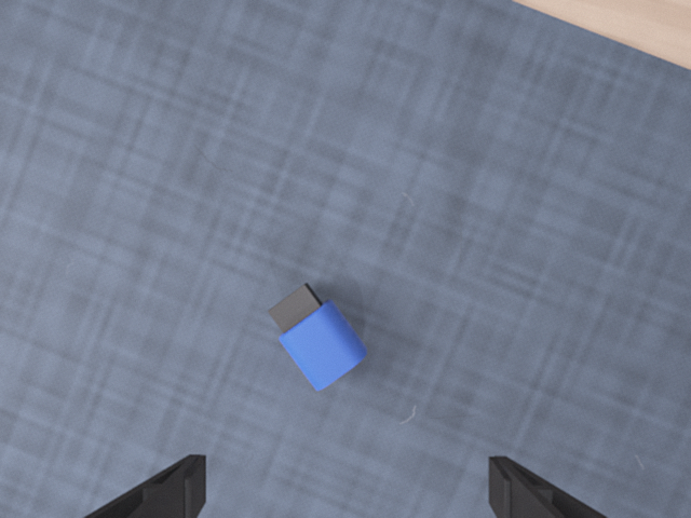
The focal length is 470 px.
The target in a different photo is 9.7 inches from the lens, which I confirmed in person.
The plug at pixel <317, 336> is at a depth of 7 inches.
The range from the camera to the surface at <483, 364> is 7 inches.
